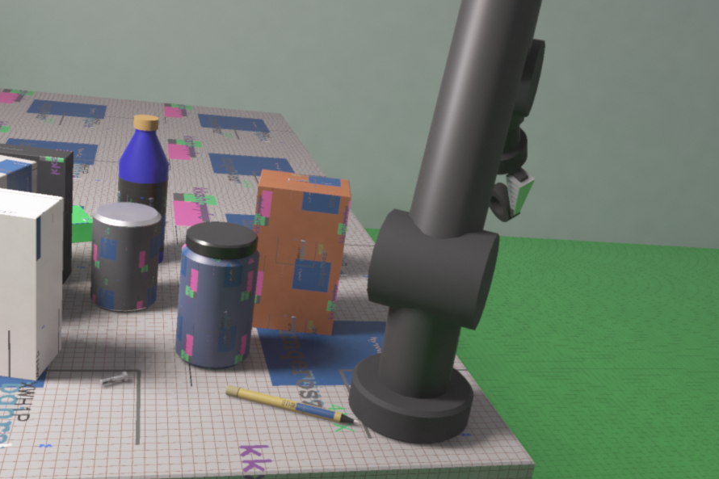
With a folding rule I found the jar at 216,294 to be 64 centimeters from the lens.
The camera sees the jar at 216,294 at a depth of 64 centimeters.
